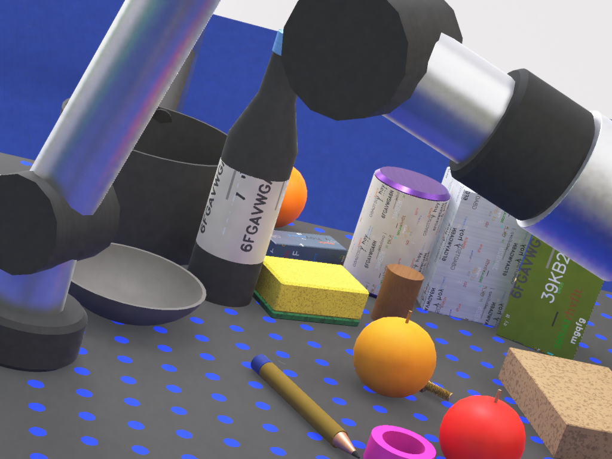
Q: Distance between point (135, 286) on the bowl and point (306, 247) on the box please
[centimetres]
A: Roughly 23.5 centimetres
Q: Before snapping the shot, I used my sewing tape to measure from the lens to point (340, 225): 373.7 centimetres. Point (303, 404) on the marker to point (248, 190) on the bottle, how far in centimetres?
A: Roughly 21.2 centimetres
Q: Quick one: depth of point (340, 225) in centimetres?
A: 373.7 centimetres
